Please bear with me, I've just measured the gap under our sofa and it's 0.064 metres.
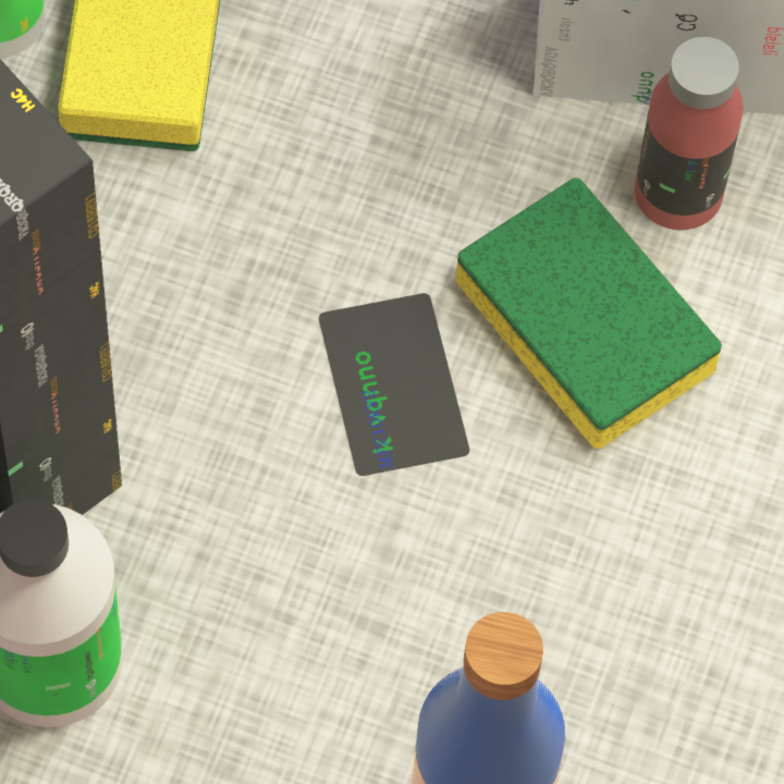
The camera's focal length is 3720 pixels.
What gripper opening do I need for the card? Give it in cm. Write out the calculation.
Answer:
Distance from the camera: about 173.3 cm
Edges: (337, 398), (448, 371)
Apparent size = sqrt((448 - 337)^2 + (398 - 371)^2) = 114 px
Physical size = distance from the camera * apparent size / focal length = 173.3 * 114 / 3720 = 5.3 cm
